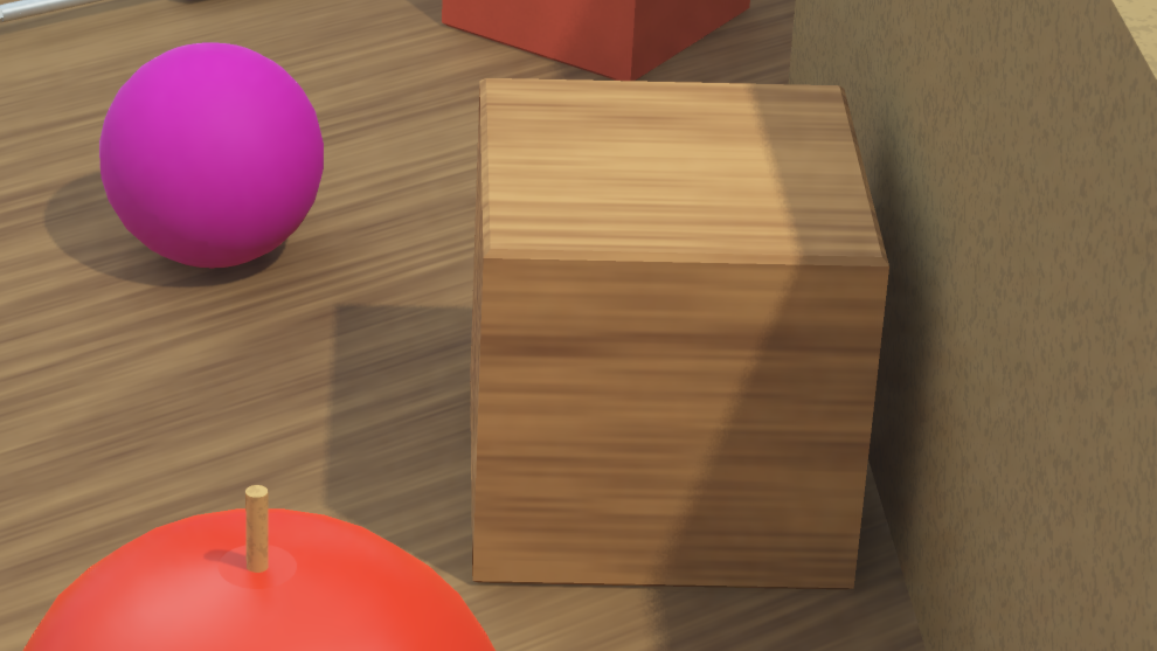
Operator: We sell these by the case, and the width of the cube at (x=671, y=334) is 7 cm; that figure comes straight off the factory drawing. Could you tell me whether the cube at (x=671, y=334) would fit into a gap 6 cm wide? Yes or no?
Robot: no
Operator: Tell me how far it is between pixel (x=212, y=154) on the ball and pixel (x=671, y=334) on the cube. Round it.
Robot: about 13 cm
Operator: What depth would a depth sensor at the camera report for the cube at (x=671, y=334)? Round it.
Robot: about 53 cm
